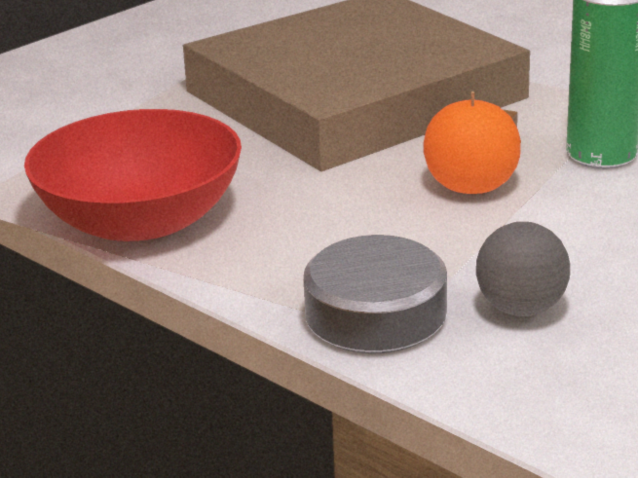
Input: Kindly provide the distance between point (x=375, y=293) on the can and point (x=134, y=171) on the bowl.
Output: approx. 26.7 cm
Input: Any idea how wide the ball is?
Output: approx. 5.5 cm
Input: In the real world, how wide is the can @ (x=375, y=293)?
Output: approx. 8.2 cm
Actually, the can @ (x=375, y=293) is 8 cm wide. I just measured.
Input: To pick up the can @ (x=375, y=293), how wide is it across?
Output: 8 cm
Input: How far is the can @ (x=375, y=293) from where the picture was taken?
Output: approx. 75.3 cm
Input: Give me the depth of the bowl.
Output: approx. 93.4 cm
